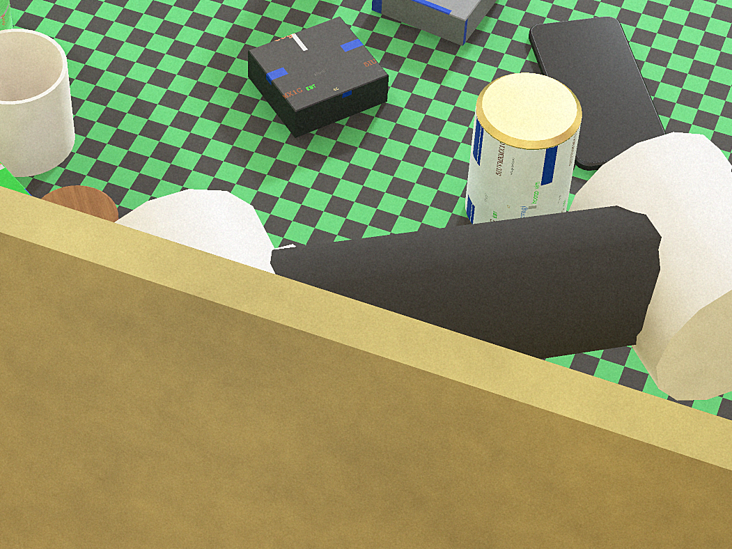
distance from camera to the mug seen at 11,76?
151.7 cm

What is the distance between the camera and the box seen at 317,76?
153 cm

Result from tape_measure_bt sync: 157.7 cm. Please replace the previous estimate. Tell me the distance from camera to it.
157.7 cm

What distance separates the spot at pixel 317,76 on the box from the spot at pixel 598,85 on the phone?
22.6 cm

